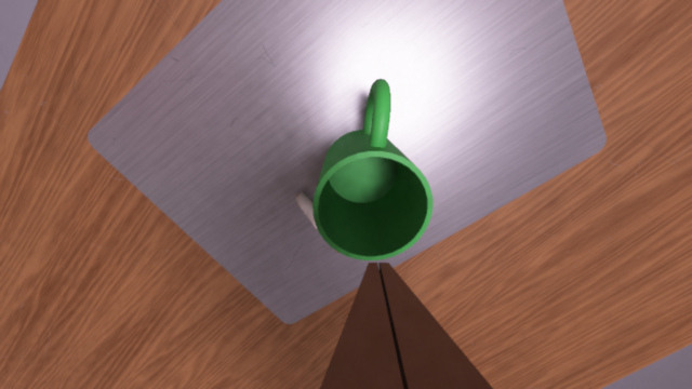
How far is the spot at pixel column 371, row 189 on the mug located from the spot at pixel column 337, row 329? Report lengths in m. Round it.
approximately 0.18 metres
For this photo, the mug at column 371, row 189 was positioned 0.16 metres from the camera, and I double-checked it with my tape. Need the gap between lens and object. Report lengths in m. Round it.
0.16 metres
